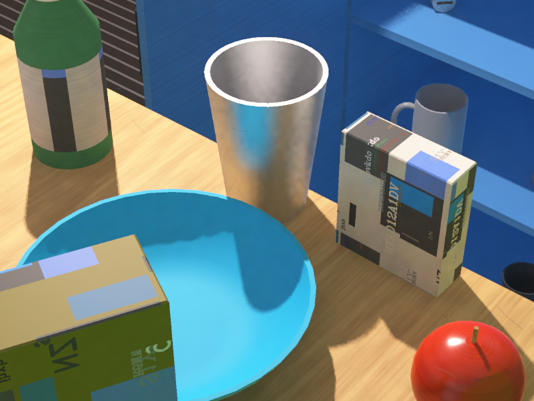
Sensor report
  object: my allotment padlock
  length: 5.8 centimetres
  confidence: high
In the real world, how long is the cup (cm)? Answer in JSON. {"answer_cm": 10.5}
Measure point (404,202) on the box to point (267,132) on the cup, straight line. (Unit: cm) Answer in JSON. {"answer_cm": 9.1}
